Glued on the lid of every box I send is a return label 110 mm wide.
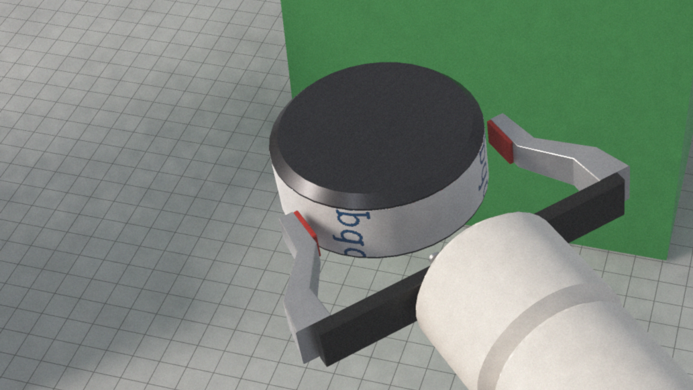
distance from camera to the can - 515 mm
